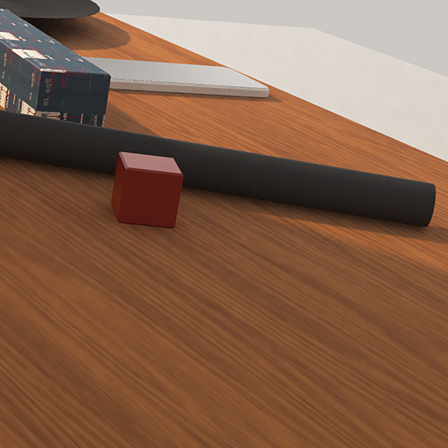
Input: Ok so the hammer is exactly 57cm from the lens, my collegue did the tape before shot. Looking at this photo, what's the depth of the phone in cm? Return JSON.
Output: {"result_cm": 79}
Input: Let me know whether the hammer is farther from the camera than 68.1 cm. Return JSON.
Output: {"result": false}
